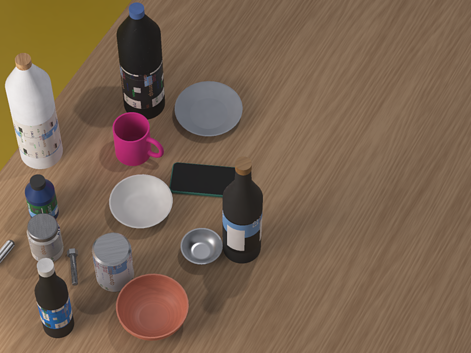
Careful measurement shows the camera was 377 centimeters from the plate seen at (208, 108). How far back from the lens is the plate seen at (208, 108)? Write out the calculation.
Depth = 377.0 cm (your figure)
So the depth is 377.0 cm.
